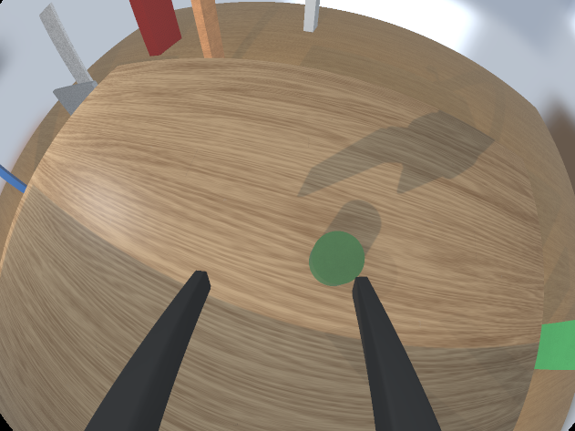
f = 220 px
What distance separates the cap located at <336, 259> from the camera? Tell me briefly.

Around 6.2 inches.

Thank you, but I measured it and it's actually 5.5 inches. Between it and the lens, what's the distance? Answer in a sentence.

I'll go with the given 5.5 inches.

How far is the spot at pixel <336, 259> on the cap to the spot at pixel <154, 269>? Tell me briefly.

Straight line: 5.5 inches.

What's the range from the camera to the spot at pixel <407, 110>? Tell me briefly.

8.8 inches from the camera.

